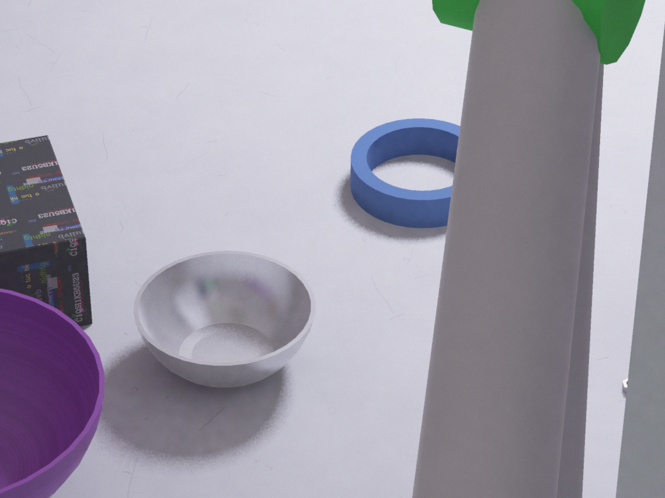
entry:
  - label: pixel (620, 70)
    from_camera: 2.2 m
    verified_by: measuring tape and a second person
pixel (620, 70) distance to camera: 2.2 m
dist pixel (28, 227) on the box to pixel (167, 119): 0.3 m
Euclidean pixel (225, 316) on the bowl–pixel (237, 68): 0.37 m
